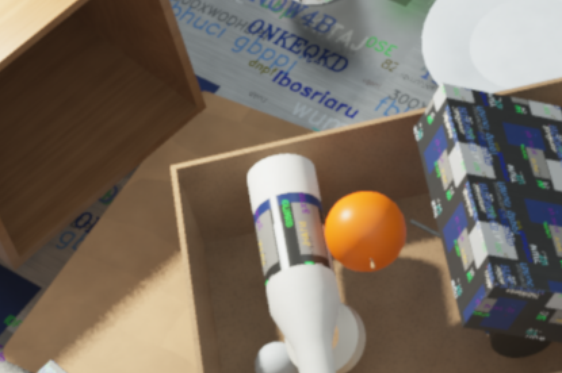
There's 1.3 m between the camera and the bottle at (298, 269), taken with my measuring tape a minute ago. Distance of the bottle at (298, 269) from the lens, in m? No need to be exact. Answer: 1.3 m.
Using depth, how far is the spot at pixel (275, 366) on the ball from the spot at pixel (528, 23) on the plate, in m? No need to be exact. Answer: About 0.3 m.
